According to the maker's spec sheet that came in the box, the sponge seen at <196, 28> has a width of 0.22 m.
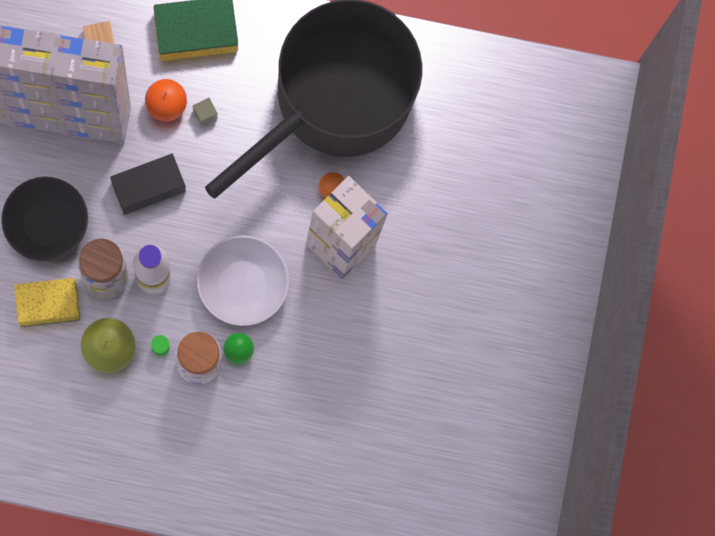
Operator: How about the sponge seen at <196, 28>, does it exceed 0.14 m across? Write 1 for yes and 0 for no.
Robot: 1
